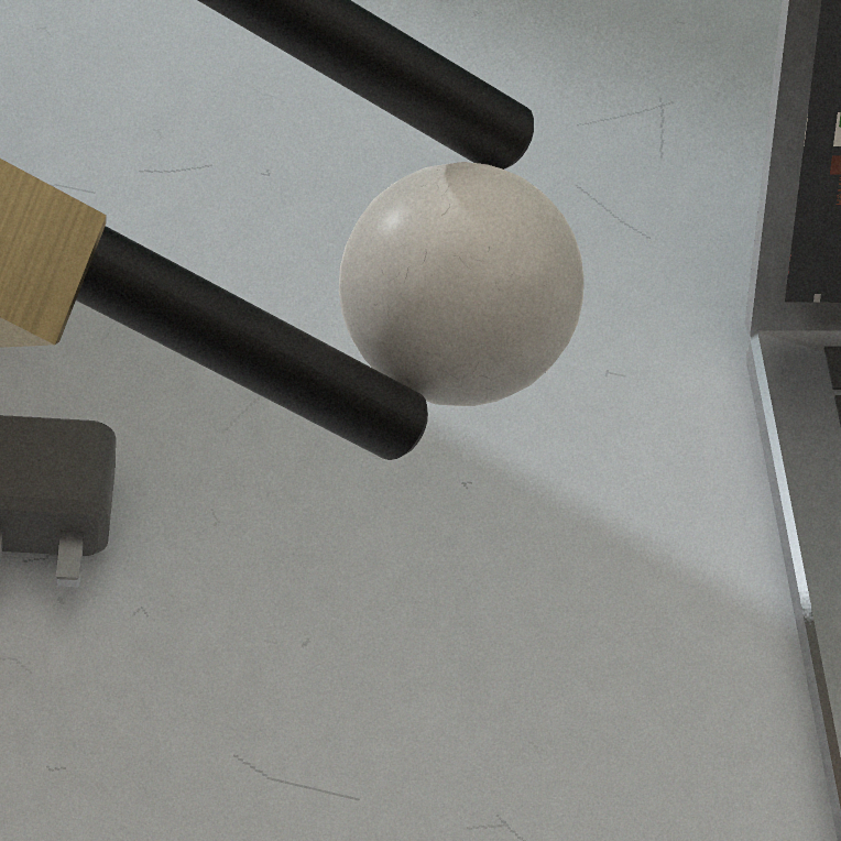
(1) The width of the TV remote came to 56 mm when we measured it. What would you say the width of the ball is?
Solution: 42 mm
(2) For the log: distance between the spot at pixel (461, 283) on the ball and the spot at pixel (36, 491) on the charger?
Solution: 314 mm
